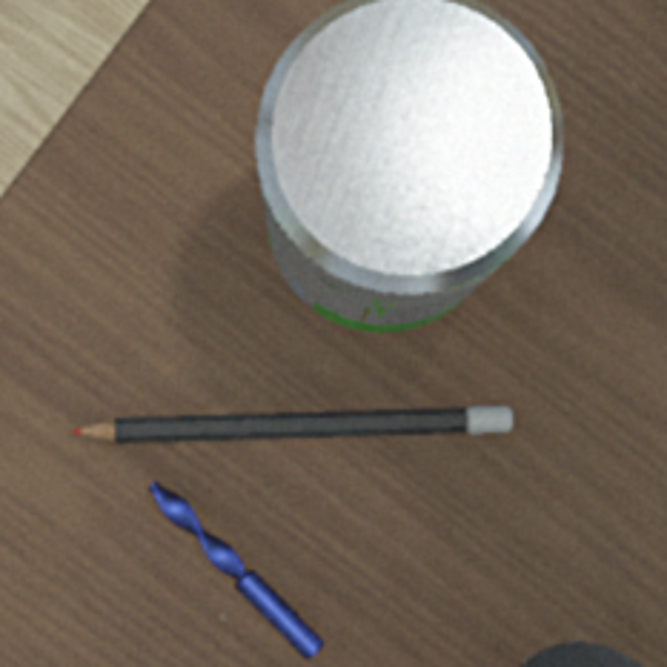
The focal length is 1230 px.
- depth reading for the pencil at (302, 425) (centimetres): 39.5
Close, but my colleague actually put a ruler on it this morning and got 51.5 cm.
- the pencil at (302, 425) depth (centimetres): 51.5
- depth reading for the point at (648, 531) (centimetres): 52.5
